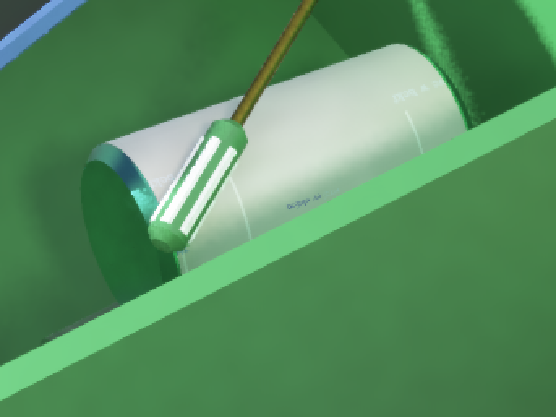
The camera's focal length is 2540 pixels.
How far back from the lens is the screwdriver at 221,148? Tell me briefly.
The depth is 80.5 centimeters.

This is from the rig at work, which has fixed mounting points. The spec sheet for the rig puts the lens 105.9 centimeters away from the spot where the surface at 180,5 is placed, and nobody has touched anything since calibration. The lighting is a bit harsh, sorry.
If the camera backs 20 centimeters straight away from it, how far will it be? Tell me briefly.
That would be 125.9 centimeters.

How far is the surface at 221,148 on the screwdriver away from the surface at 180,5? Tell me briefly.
It comes to 26.3 centimeters.

